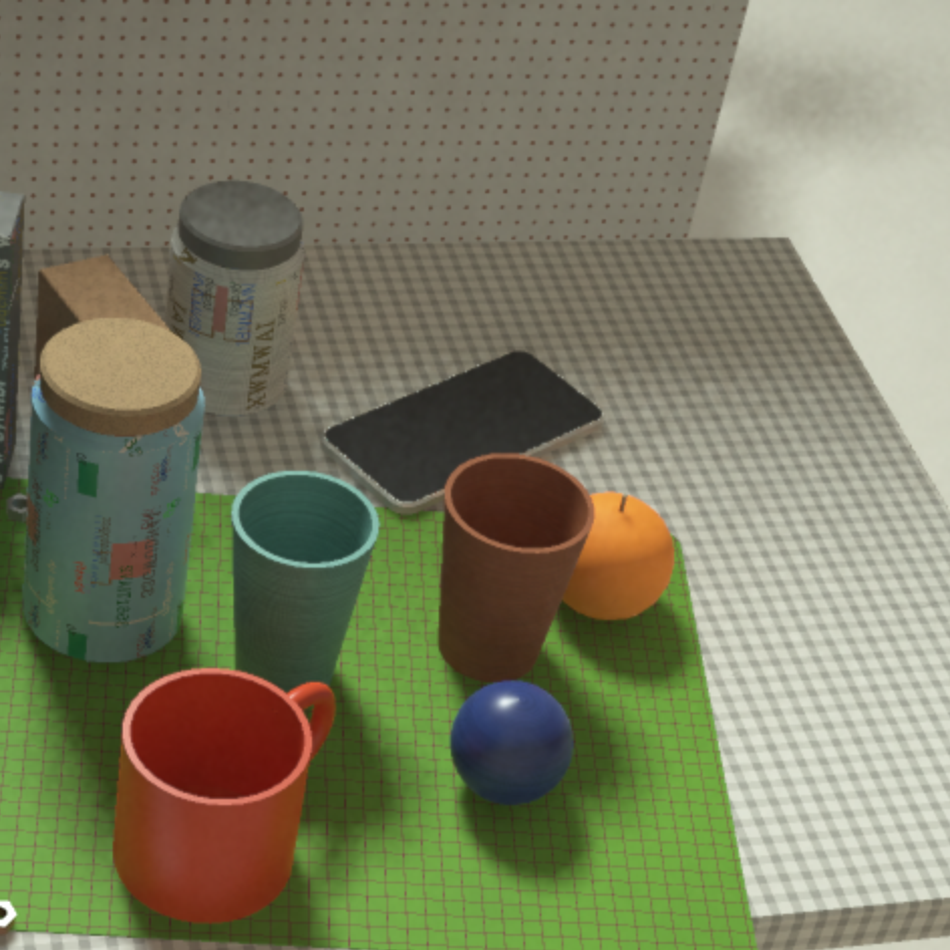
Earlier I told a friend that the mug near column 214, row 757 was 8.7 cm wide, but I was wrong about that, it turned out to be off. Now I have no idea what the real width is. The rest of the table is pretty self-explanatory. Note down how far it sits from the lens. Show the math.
Actual span ≈ 7.7 cm
Opposite edges: (118, 782), (299, 809)
Span in pixels = √((299 - 118)² + (809 - 782)²) = 183 px
Focal length ≈ 2380 px
Depth = focal length · actual span / span in pixels = 2380 · 7.7 / 183 = 100.1 cm
